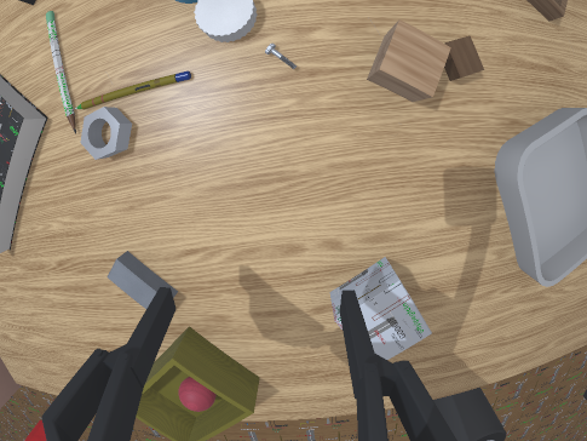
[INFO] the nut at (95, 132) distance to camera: 22 centimetres
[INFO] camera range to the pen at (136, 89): 21 centimetres
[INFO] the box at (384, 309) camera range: 22 centimetres
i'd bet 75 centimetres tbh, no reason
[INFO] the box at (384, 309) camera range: 22 centimetres
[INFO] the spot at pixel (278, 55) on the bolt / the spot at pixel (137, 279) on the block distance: 22 centimetres
